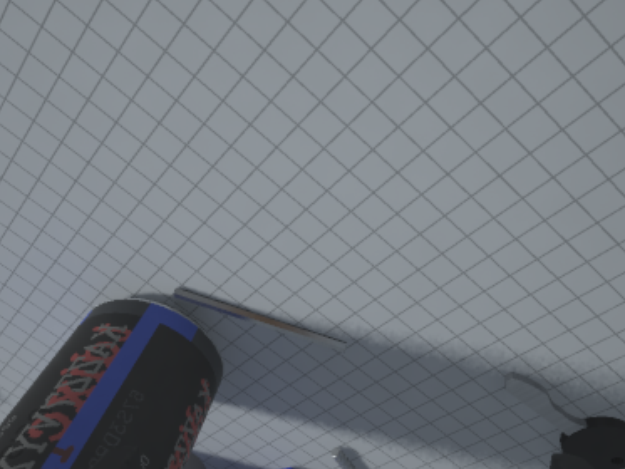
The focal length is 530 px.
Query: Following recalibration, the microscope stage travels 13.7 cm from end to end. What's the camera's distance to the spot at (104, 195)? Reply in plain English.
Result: The camera is separated from the spot at (104, 195) by 16.1 cm.
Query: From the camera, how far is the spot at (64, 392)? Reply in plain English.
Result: The spot at (64, 392) is at a depth of 14.8 cm.
